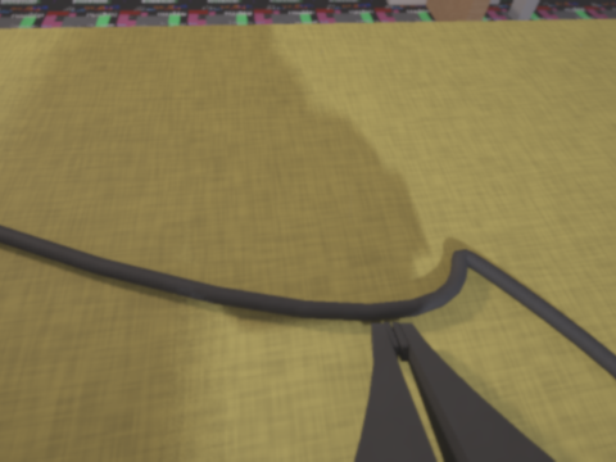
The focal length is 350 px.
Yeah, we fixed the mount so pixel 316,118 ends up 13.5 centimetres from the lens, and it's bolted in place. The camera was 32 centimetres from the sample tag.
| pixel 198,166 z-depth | 12 centimetres. |
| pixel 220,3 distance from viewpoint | 126.2 centimetres. |
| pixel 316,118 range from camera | 13.5 centimetres. |
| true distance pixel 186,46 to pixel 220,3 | 135.3 centimetres. |
